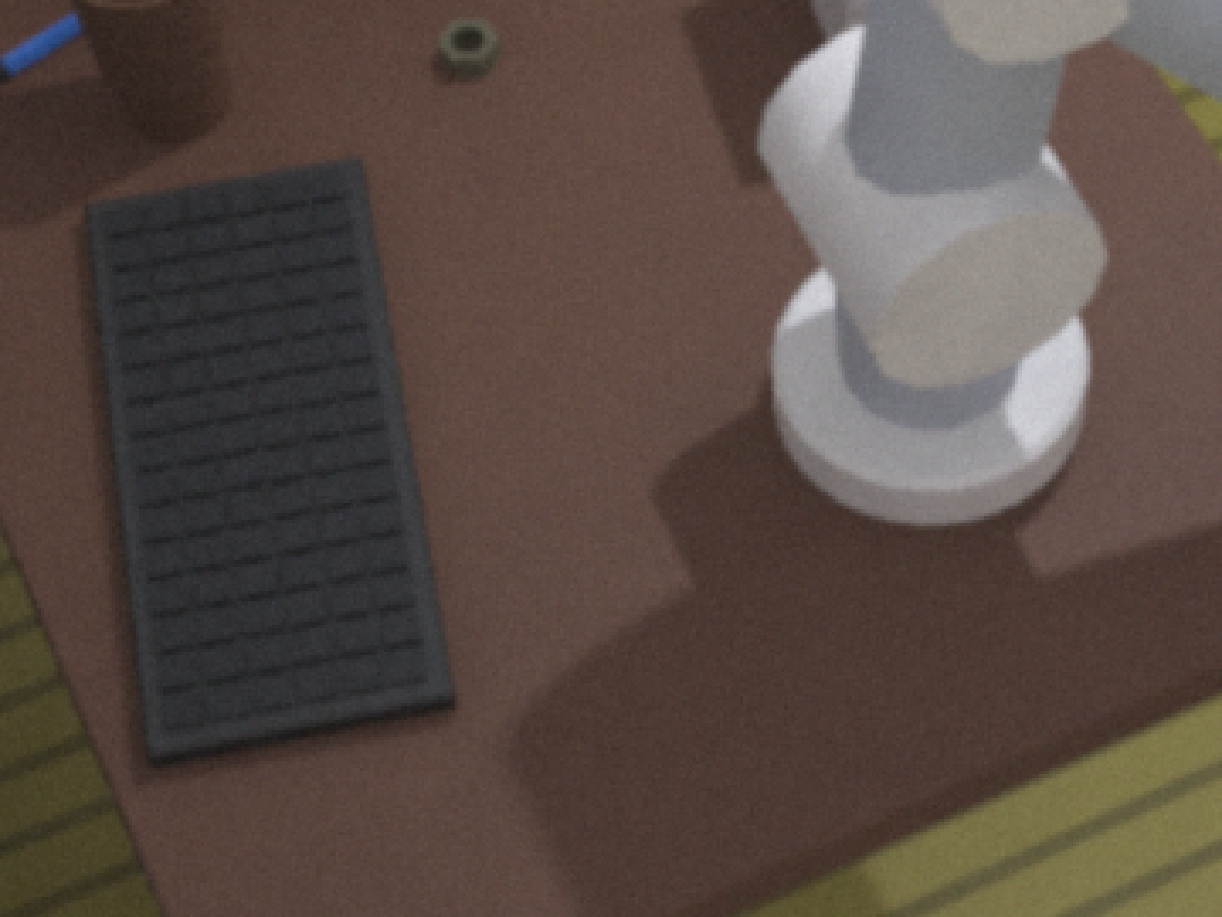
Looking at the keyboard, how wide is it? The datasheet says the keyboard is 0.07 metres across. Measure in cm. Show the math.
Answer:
Physical span ≈ 7.0 cm (given)
Answer: 7.0 cm
